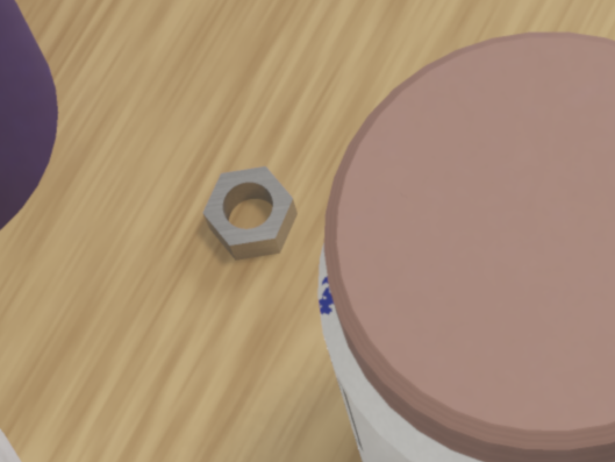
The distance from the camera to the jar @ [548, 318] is 24.6 centimetres.
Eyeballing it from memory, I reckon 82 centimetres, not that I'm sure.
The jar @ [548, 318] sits 24.6 centimetres from the camera.
